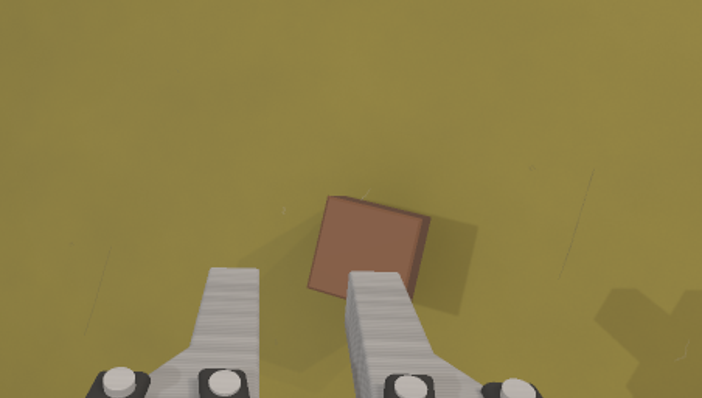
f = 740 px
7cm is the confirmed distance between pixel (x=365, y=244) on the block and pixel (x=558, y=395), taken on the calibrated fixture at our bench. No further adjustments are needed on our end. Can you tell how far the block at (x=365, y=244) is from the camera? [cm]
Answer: About 21cm
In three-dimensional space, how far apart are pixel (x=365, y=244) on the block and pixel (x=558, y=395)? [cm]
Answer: 7cm
